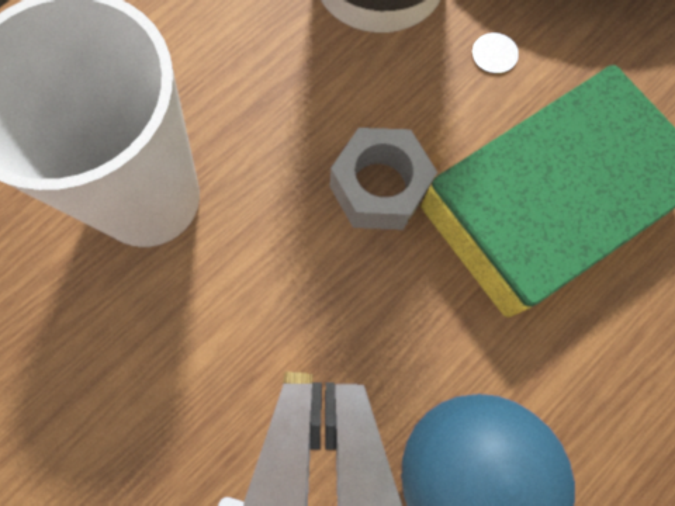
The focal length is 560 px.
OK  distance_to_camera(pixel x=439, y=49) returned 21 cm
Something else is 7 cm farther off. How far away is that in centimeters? 28 cm
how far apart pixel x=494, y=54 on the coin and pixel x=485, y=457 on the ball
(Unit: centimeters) 14 cm
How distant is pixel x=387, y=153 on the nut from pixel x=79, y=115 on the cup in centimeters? 10 cm
